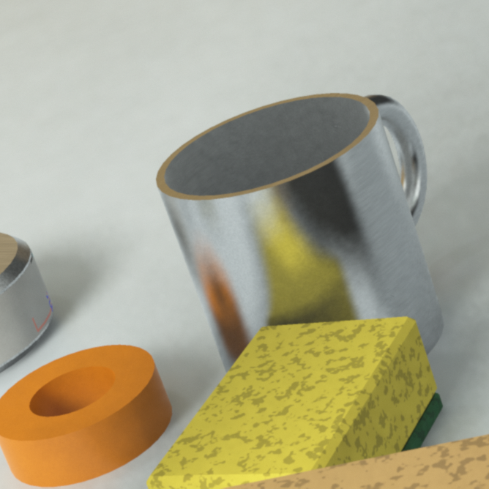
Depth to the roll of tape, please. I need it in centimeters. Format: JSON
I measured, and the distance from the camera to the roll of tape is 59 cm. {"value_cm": 59}
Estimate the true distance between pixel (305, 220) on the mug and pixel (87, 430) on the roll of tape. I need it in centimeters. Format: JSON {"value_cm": 10.3}
